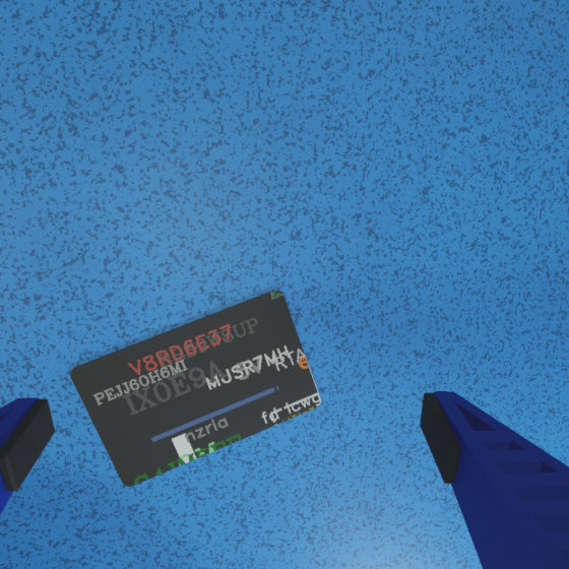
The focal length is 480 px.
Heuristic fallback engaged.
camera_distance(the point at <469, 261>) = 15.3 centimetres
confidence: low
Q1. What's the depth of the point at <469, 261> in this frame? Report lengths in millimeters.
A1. 205

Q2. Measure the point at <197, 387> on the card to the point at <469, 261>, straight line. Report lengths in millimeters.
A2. 125

